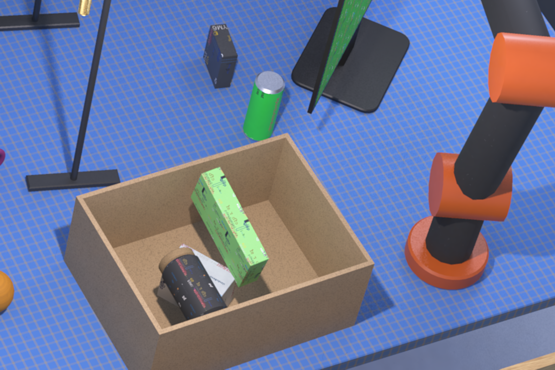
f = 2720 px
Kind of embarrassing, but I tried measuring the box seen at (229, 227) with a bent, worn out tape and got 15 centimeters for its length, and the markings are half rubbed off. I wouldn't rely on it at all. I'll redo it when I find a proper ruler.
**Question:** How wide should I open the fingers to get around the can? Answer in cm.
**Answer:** About 5 centimeters

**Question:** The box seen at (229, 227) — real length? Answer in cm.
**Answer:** About 20 centimeters

